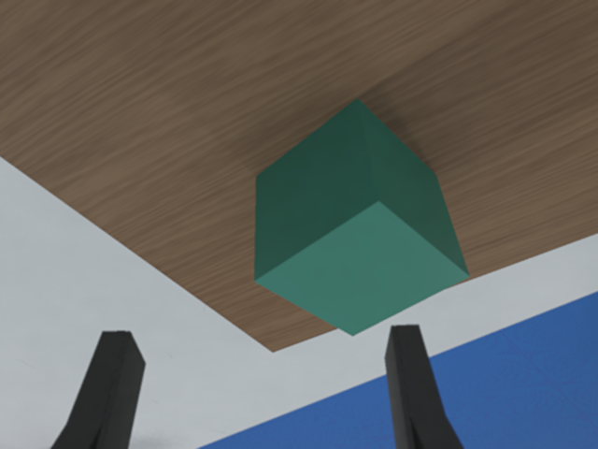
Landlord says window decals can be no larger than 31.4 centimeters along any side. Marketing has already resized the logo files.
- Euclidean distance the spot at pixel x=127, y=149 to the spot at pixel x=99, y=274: 8.5 centimeters
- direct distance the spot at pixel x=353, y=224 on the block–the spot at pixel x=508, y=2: 8.7 centimeters
